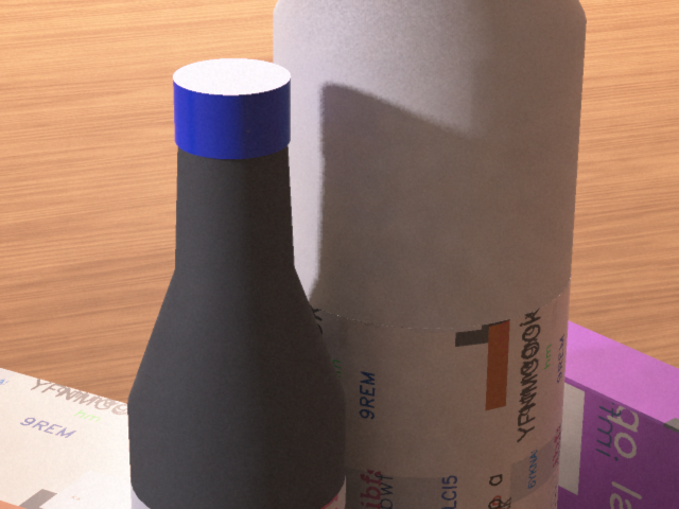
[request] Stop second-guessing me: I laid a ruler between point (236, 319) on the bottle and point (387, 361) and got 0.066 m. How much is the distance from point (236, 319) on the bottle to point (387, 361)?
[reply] 0.066 m
